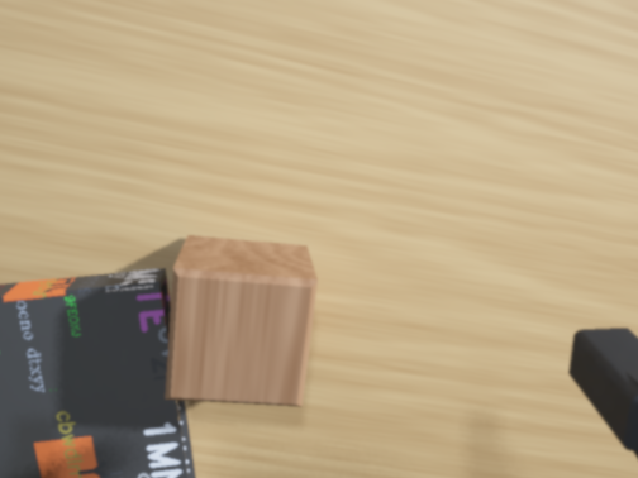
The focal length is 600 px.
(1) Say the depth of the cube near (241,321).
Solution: 13 centimeters
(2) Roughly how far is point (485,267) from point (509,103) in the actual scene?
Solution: 4.5 centimeters
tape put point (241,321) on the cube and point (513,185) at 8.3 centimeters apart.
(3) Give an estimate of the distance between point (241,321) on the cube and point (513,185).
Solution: 8.3 centimeters
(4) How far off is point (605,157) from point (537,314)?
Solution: 4.7 centimeters
